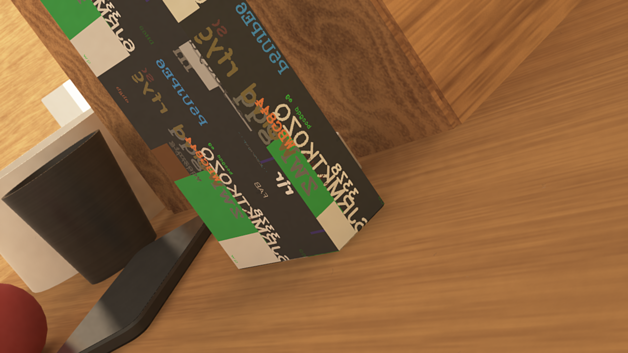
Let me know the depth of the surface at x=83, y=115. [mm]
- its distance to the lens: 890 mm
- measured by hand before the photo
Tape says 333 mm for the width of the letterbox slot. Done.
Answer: 890 mm
